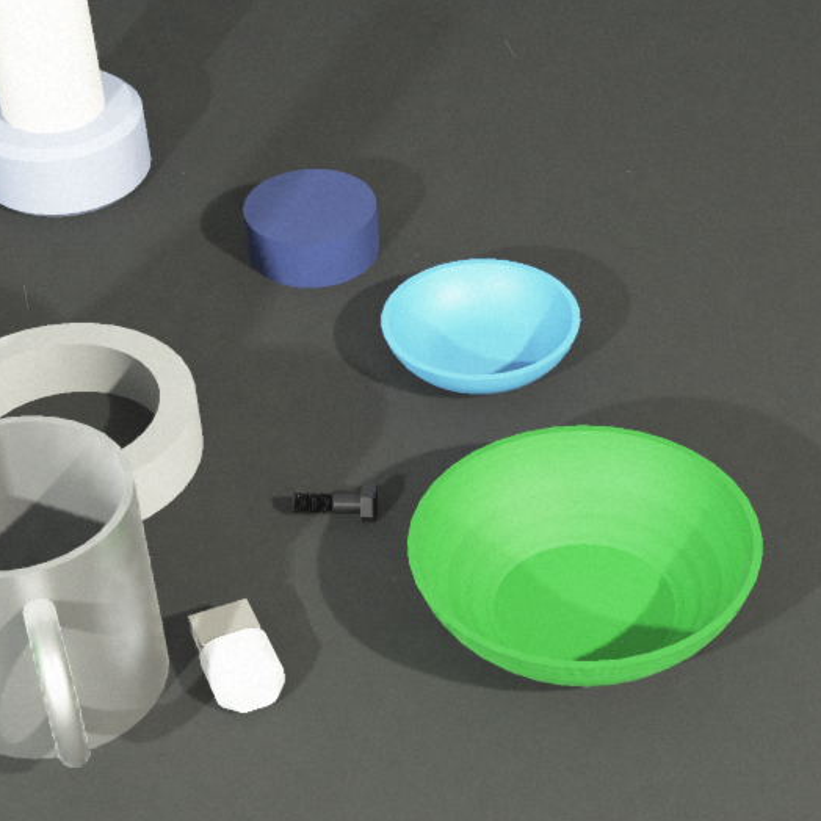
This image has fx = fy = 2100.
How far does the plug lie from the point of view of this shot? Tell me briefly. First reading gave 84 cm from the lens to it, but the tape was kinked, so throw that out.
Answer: 71.4 cm or so.
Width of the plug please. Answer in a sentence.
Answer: It measures about 2.4 cm.
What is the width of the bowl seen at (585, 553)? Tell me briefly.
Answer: Somewhere near 12.1 cm.
